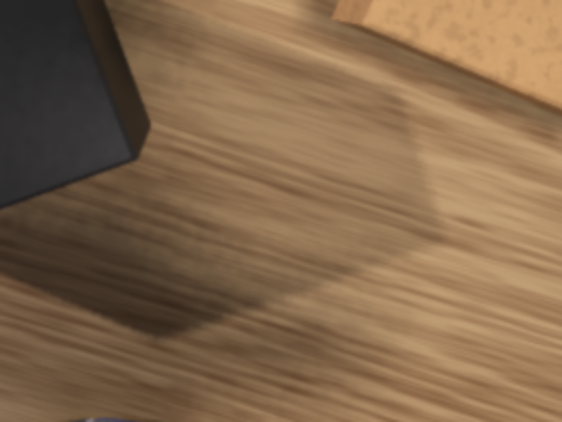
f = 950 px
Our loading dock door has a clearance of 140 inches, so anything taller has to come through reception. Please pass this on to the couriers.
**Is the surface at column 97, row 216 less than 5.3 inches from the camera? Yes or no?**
no

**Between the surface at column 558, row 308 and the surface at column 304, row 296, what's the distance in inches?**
The surface at column 558, row 308 and the surface at column 304, row 296 are 2.2 inches apart.

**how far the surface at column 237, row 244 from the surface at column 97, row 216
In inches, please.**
Measured point to point, the surface at column 237, row 244 and the surface at column 97, row 216 are 1.2 inches apart.

